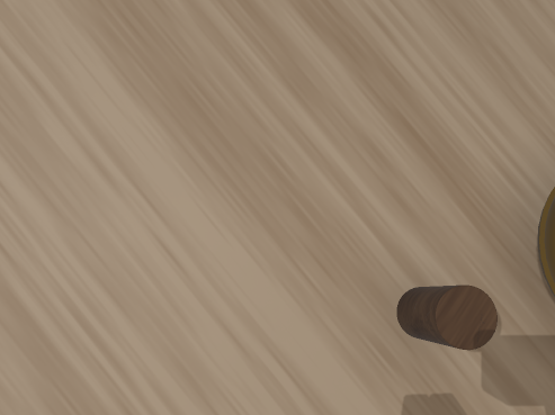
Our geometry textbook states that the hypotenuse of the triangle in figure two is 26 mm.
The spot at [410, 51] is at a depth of 322 mm.
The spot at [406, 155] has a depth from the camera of 310 mm.
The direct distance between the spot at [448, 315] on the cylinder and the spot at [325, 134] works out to 132 mm.
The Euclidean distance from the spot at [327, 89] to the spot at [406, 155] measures 64 mm.
